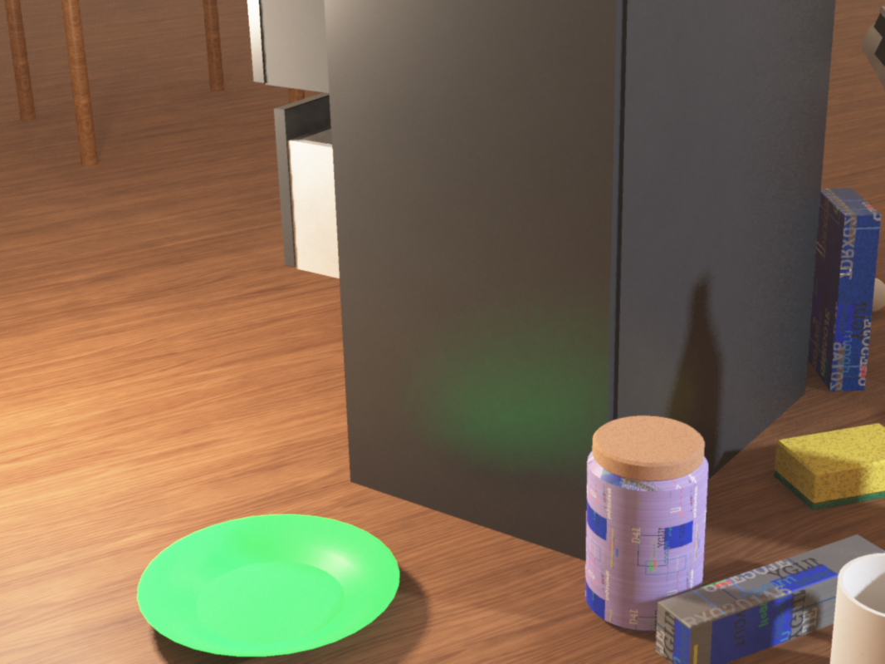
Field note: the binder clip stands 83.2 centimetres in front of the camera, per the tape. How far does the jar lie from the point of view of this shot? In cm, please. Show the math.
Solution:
True span ~ 8.4 cm
Edges: (587, 523), (704, 524)
Apparent span = sqrt((704 - 587)**2 + (524 - 523)**2) = 117 px
Focal length ~ 1450 px
Depth = focal length * true span / apparent span = 1450 * 8.4 / 117 = 104.1 cm
